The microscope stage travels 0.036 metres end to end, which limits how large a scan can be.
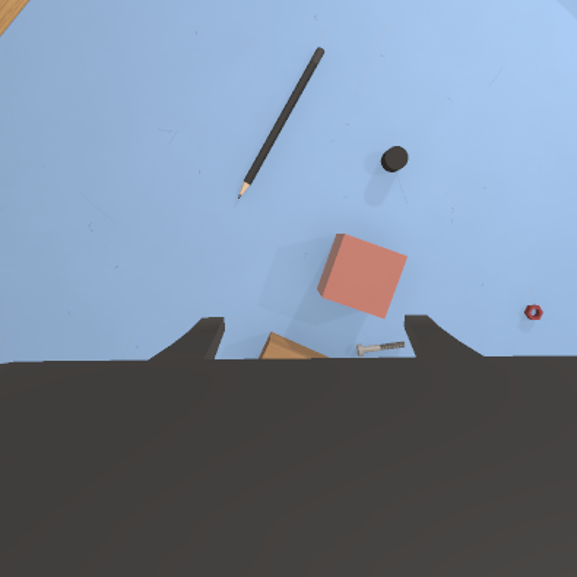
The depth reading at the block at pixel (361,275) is 0.344 metres.
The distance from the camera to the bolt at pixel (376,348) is 0.397 metres.
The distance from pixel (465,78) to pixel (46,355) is 0.449 metres.
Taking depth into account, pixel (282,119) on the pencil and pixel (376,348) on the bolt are 0.219 metres apart.
